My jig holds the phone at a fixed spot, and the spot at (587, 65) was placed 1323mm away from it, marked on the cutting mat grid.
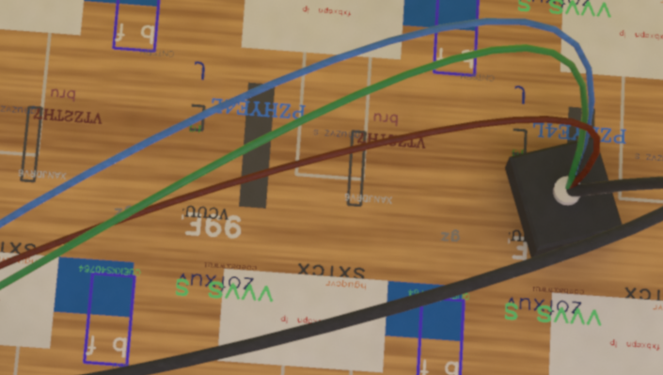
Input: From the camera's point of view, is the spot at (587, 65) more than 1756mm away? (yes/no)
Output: no
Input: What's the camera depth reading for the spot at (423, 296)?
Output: about 1194mm
